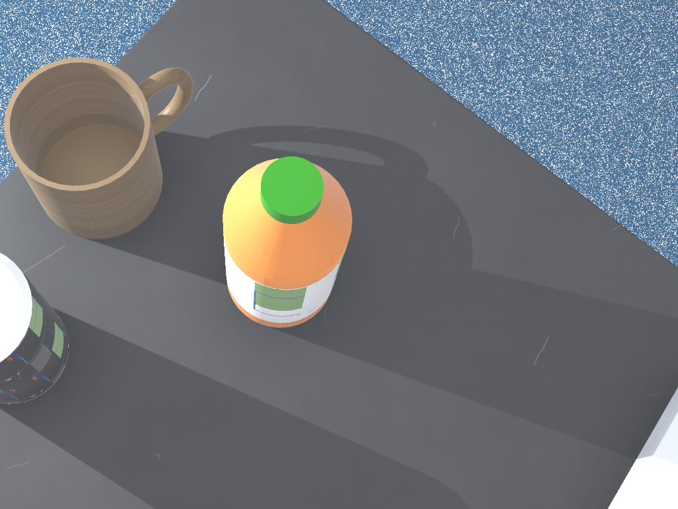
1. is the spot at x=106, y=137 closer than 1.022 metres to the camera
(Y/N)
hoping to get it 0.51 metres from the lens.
Y
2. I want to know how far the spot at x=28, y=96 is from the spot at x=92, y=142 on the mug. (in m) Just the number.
0.082
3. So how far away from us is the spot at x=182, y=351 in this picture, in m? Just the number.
0.64
